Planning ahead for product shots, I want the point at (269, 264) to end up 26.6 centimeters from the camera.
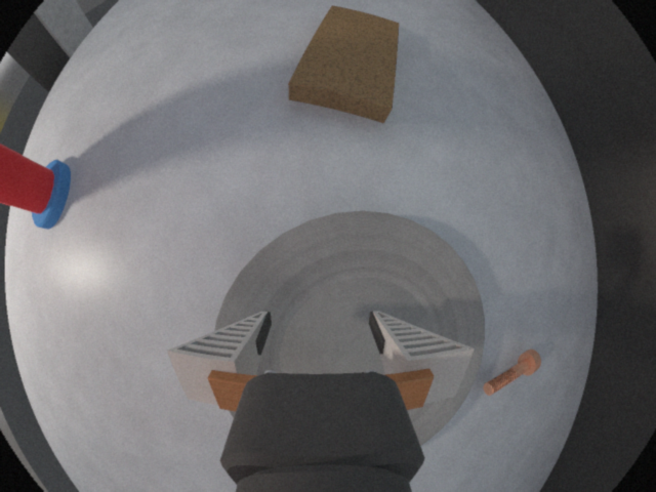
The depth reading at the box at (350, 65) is 18 centimeters.
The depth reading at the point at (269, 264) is 15.8 centimeters.
